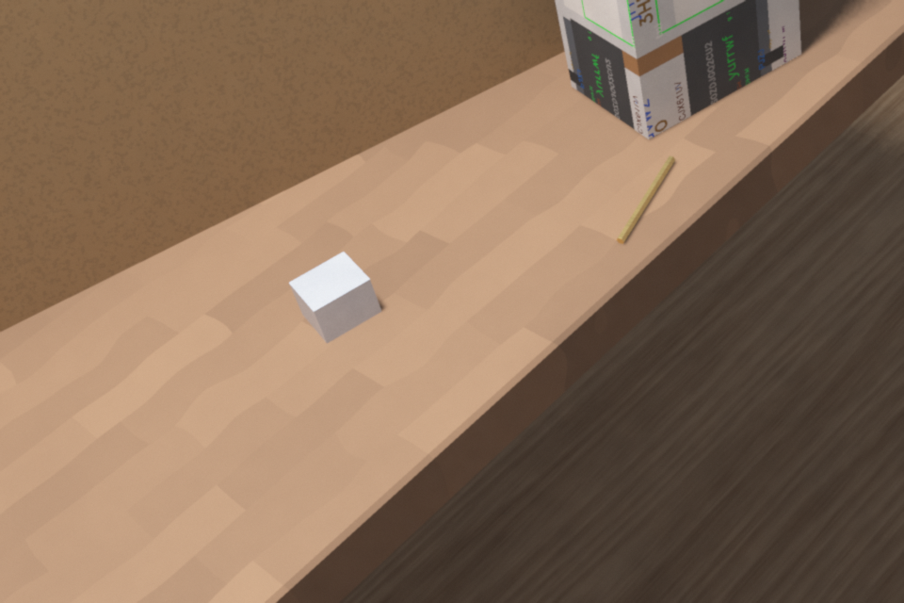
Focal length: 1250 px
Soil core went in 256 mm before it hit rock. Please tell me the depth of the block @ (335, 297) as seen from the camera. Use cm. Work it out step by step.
True size ≈ 3.3 cm
Edge pixels: (304, 315), (368, 278)
Apparent size = √((368 - 304)² + (315 - 278)²) = 74 px
Distance = focal length × true size / apparent size = 1250 × 3.3 / 74 = 55.7 cm
